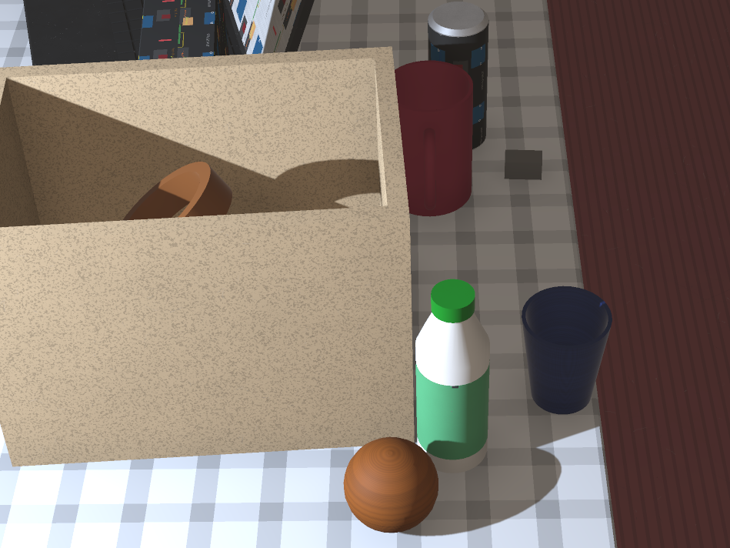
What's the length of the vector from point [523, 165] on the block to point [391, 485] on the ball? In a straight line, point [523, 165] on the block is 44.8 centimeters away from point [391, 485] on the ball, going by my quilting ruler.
44.8 centimeters.
